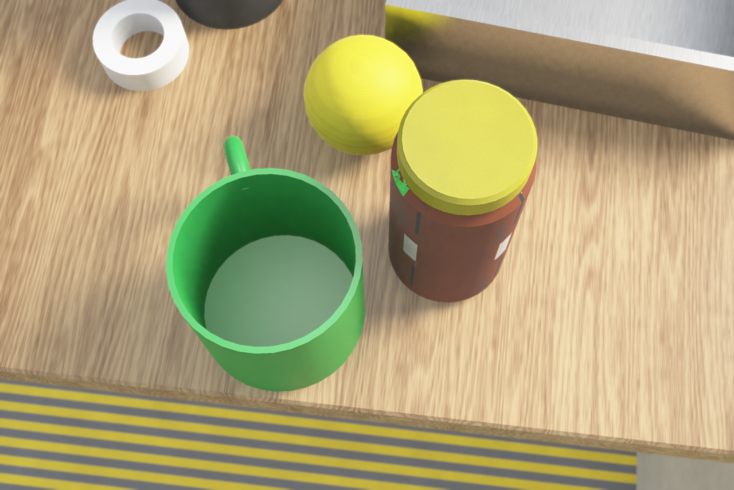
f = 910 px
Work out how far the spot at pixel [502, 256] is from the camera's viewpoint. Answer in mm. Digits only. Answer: 461
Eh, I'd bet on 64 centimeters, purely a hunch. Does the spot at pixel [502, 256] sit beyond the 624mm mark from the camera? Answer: No.
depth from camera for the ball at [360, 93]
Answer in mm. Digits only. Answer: 477
